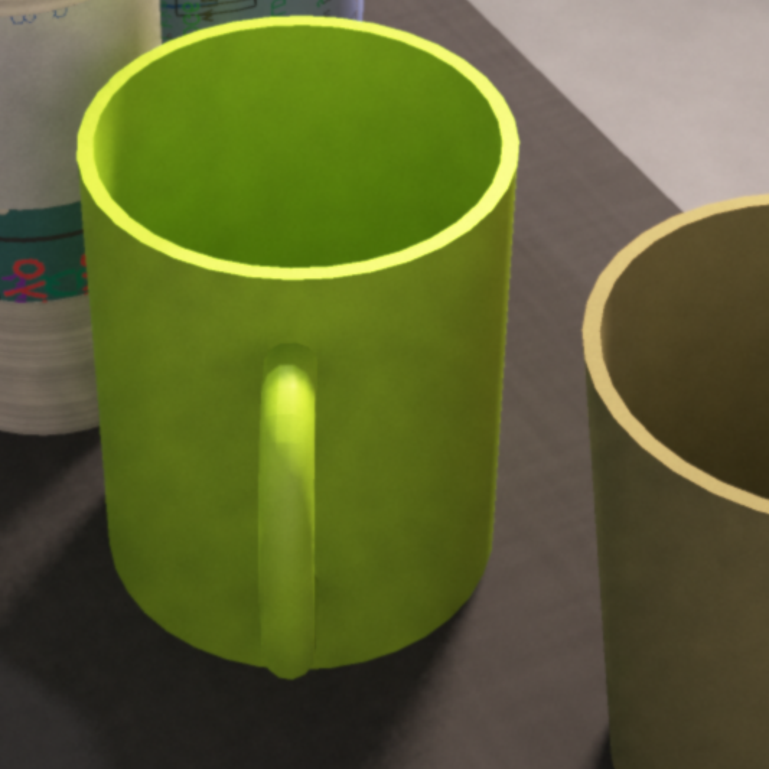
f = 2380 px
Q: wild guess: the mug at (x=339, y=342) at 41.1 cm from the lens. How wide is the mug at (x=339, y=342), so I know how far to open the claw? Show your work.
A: Distance ≈ 47.2 cm
Edge pixels: (94, 347), (504, 347)
Size in the image = 504 − 94 = 410 px
Actual size = distance × size in the image / focal length = 47.2 × 410 / 2380 = 8.1 cm
